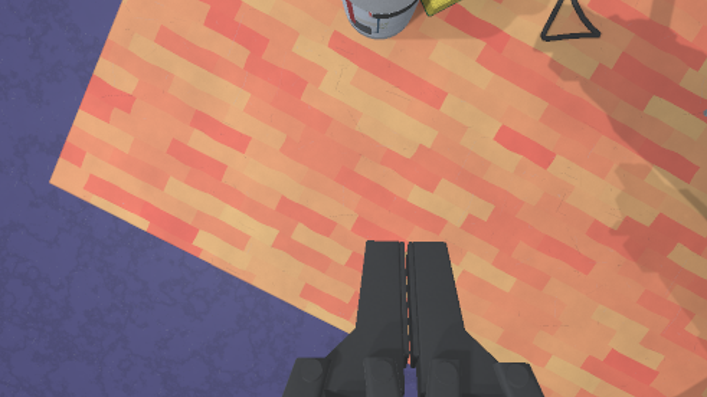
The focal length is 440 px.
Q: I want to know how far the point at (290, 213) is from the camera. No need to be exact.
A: approx. 46 centimetres
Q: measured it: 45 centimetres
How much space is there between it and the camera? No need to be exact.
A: 45 centimetres
